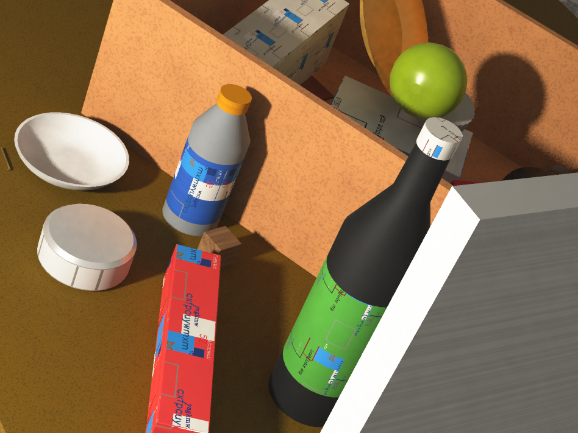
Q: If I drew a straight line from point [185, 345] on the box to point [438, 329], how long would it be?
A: Roughly 20.8 in in a straight line.
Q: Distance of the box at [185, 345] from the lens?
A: Around 41 in.
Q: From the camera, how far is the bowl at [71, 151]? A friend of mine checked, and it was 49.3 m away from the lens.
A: I think there's been a mix-up: it looks like 49.3 in, not 49.3 m.
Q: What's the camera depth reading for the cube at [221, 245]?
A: Approximately 46.5 in.
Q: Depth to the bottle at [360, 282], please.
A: The bottle at [360, 282] sits about 38.7 in away.
